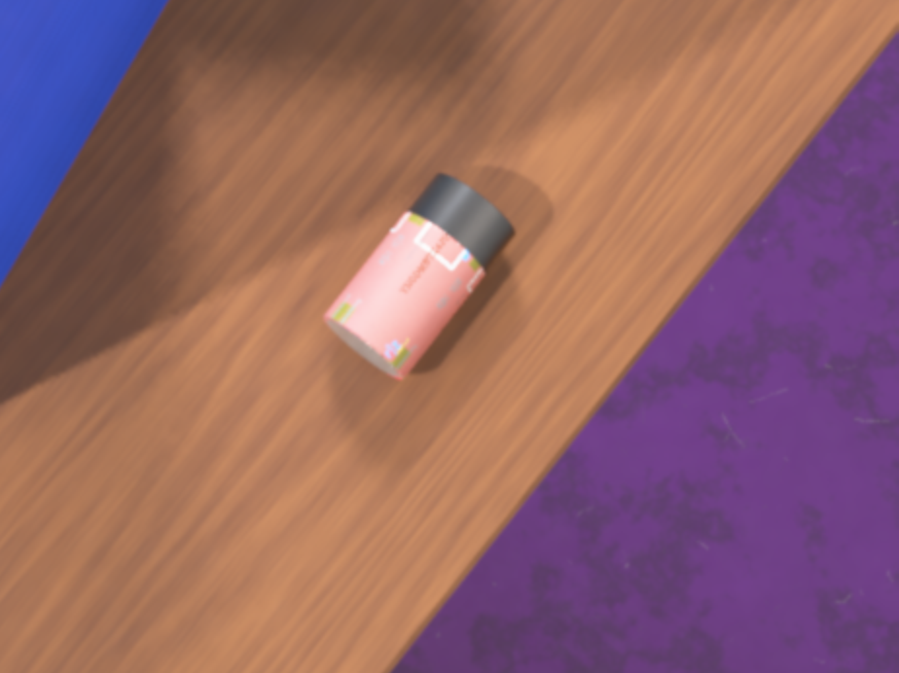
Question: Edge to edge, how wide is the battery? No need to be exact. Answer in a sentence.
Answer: The true width of the battery is 0.03 metres.

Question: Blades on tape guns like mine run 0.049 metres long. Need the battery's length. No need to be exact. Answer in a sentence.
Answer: Along its longest axis, the battery measures 0.06 metres.

